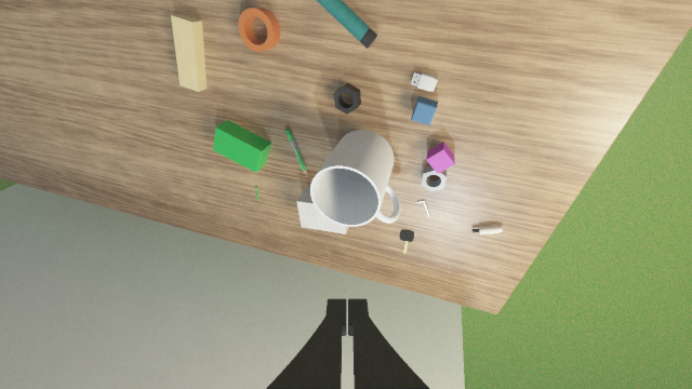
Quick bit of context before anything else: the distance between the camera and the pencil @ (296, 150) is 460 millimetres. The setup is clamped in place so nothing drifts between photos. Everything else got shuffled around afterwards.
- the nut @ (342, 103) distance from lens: 394 millimetres
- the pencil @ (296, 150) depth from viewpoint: 460 millimetres
